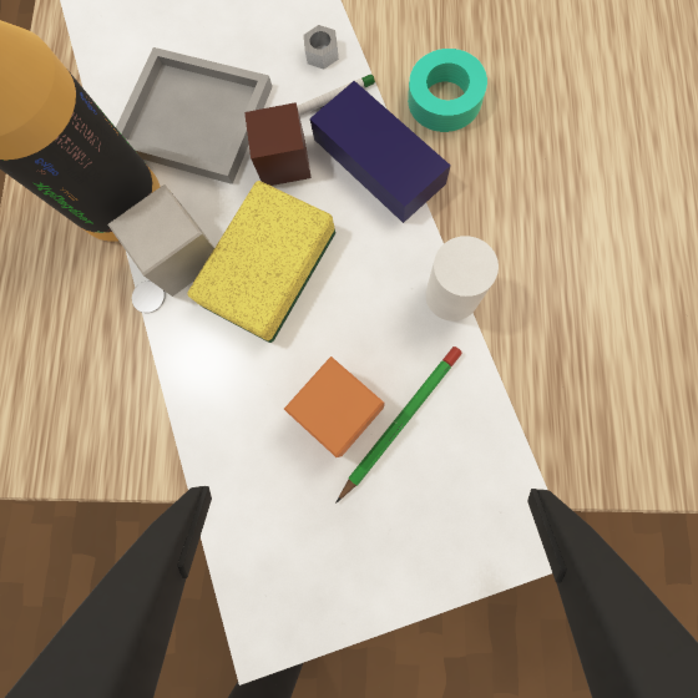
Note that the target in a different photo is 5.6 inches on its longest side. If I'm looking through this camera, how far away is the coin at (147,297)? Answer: The depth of the coin at (147,297) is 14 inches.
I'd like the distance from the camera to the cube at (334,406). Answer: The camera depth at the cube at (334,406) is 11.4 inches.
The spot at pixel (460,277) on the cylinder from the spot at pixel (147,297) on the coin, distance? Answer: The distance from the spot at pixel (460,277) on the cylinder to the spot at pixel (147,297) on the coin is 8.9 inches.
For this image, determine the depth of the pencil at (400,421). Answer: The range from the camera to the pencil at (400,421) is 12.6 inches.
